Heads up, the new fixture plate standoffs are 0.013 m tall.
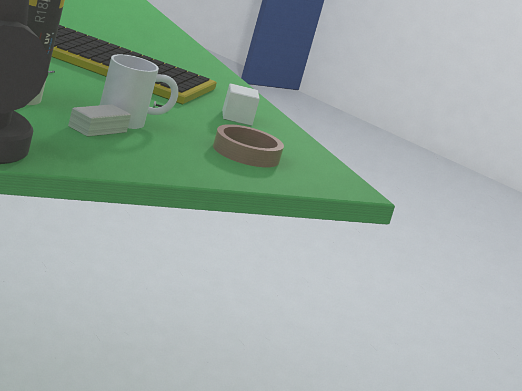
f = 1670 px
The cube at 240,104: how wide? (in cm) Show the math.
Depth ≈ 238.8 cm
Edge pixels: (225, 100), (256, 108)
Span in pixels = √((256 - 225)² + (108 - 100)²) = 32 px
Actual span = depth × span in pixels / focal length = 238.8 × 32 / 1670 = 4.6 cm
